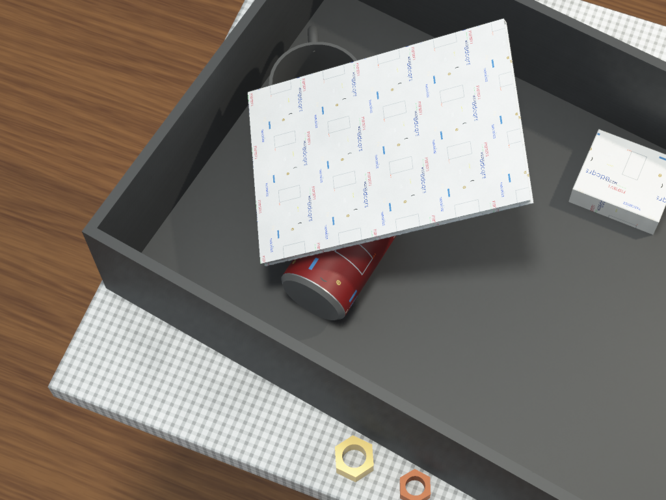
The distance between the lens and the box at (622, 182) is 124.5 cm.
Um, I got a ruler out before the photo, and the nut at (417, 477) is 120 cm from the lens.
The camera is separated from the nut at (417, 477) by 120 cm.
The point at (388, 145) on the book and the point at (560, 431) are 30.2 cm apart.
